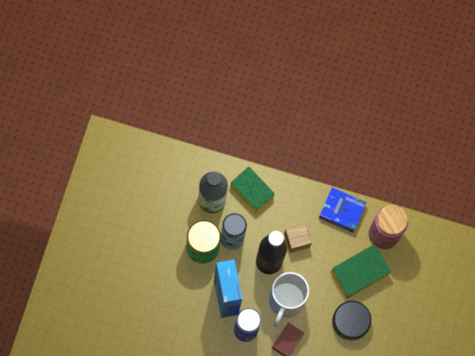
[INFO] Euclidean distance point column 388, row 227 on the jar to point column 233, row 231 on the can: 0.33 metres
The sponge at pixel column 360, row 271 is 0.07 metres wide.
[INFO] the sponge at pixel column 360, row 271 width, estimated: 0.07 metres
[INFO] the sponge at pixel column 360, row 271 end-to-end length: 0.11 metres
